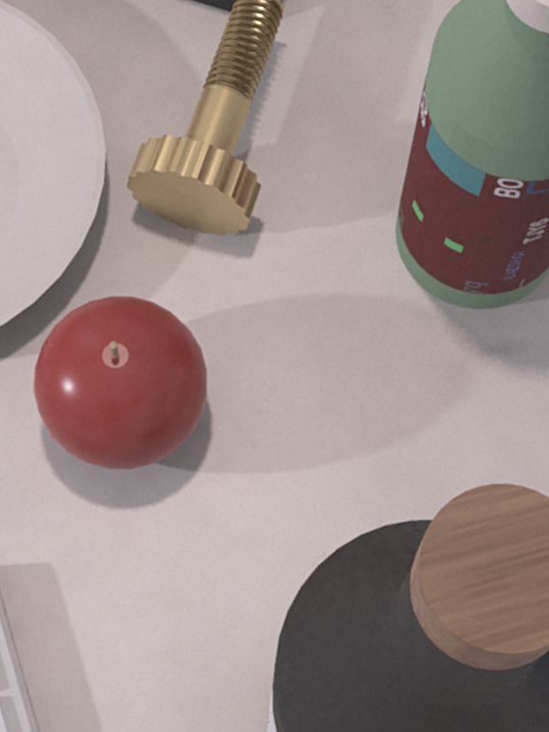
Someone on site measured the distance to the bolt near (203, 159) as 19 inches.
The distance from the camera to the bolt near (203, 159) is 19 inches.
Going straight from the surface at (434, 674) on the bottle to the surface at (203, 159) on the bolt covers 9.9 inches.
